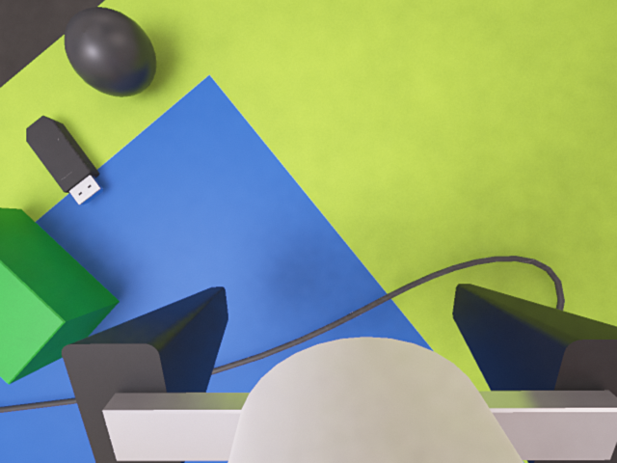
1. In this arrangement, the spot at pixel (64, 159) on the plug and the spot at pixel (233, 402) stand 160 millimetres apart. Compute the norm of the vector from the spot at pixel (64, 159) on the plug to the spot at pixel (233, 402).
160 millimetres
